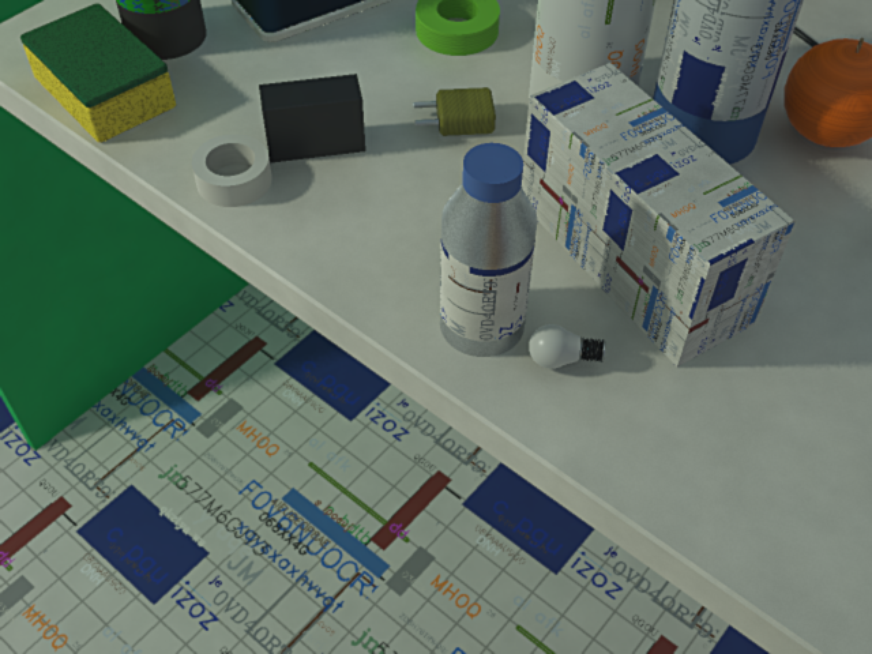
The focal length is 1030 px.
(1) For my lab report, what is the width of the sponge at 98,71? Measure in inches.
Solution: 2.7
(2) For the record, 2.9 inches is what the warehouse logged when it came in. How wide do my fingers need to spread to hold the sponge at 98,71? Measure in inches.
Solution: 2.9
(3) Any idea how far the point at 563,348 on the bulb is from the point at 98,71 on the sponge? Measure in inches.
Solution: 15.6
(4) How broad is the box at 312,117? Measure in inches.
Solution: 2.7
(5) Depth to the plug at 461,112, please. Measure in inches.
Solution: 29.3
